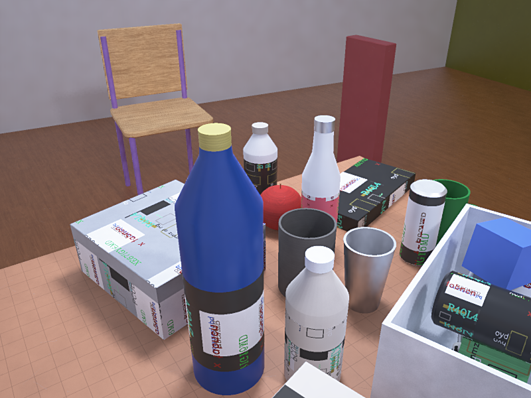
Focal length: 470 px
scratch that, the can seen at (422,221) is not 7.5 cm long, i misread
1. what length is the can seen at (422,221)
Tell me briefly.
It comes to about 13.8 cm.
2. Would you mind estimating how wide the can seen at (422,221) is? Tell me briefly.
roughly 5 cm
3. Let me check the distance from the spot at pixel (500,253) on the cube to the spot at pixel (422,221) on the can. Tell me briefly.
Estimated: 15.1 cm.
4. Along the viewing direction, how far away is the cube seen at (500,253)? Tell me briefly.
I'd say 56.5 cm.
